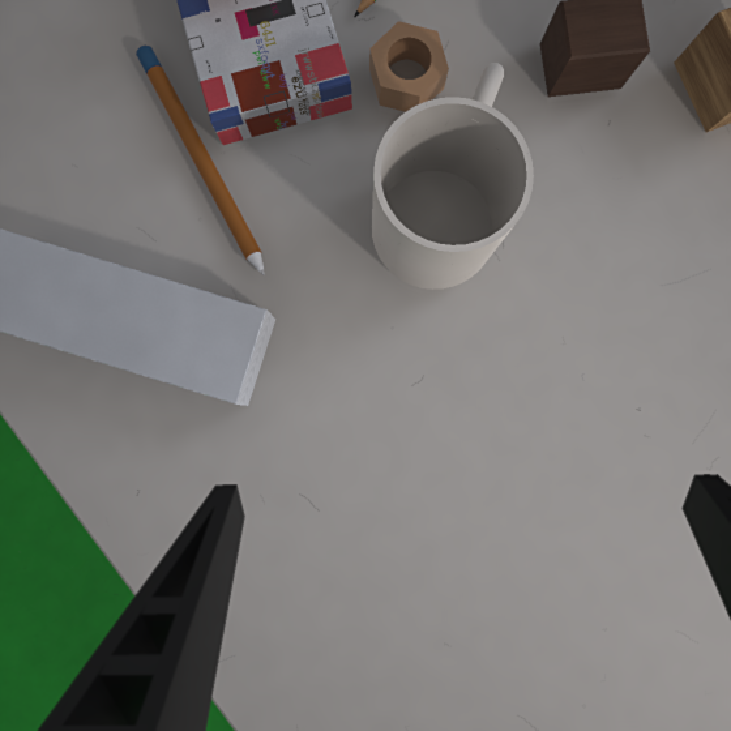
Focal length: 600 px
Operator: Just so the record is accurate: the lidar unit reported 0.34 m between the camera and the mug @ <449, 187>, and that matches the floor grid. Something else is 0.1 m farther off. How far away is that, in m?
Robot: 0.44 m.
